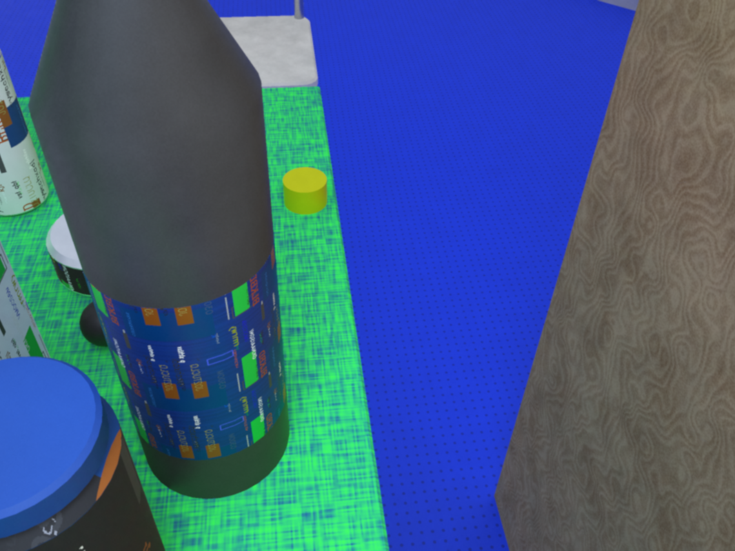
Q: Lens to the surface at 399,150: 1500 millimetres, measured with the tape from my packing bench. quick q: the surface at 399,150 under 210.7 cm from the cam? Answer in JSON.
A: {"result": true}
